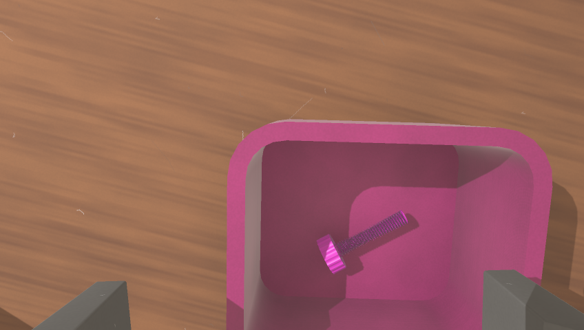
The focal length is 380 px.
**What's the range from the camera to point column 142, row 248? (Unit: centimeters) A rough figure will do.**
21 cm

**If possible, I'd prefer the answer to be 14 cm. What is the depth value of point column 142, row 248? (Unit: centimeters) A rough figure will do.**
21 cm

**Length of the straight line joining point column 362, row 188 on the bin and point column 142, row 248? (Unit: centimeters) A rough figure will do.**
13 cm

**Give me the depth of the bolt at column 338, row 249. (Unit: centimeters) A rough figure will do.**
19 cm

